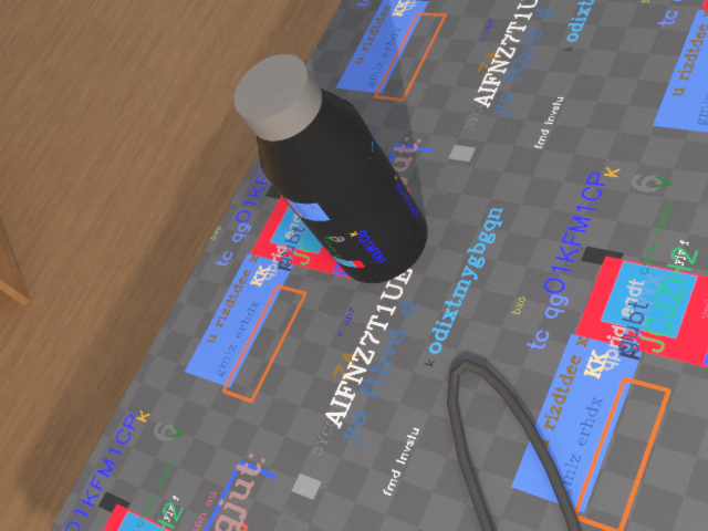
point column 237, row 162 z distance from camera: 169 centimeters
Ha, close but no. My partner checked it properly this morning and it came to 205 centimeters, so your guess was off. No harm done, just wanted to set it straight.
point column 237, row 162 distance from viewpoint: 205 centimeters
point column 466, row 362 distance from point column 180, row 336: 17.8 centimeters
